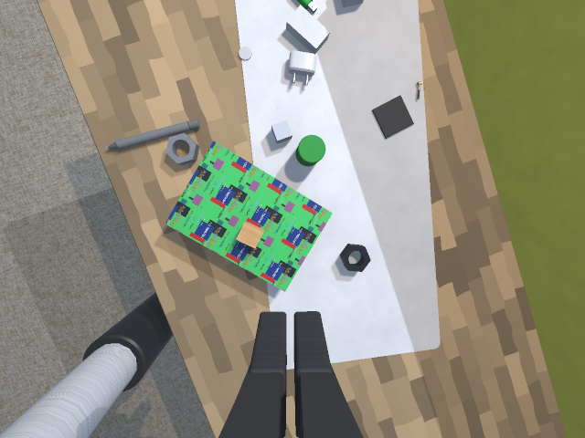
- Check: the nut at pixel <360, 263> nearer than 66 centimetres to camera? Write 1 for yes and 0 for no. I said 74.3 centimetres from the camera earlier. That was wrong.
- 1
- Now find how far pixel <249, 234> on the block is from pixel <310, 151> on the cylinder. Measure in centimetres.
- About 14.1 centimetres
